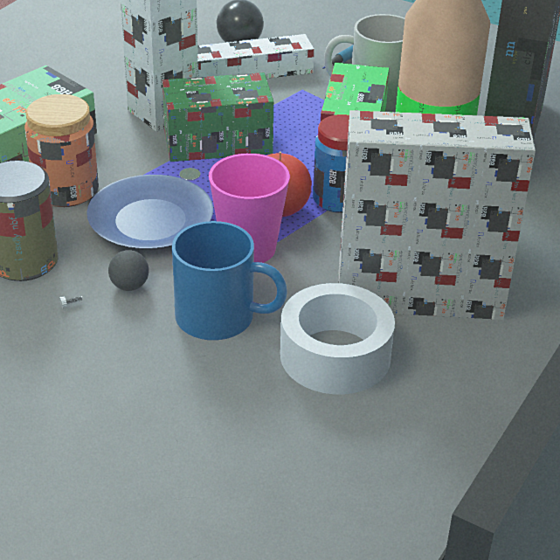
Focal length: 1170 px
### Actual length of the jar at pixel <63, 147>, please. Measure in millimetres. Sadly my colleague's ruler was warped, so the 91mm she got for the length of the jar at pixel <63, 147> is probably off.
Estimated 128mm.

